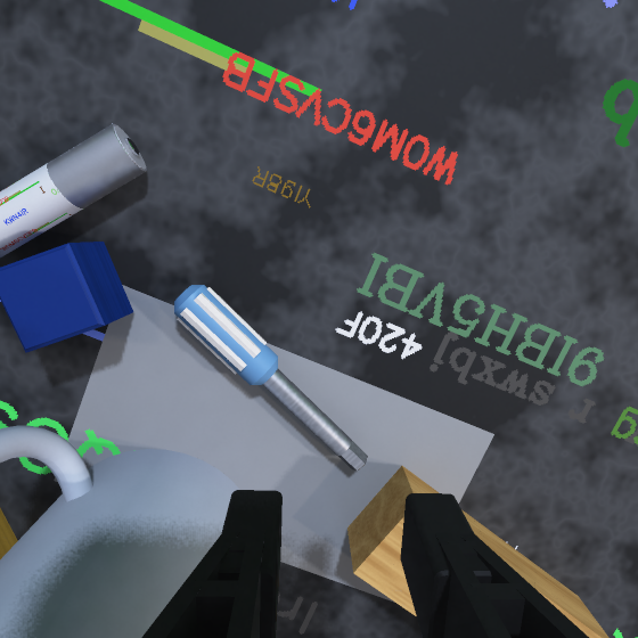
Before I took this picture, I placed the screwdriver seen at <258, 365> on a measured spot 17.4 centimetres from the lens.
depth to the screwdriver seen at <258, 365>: 17.4 centimetres
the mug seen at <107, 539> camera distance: 13.9 centimetres
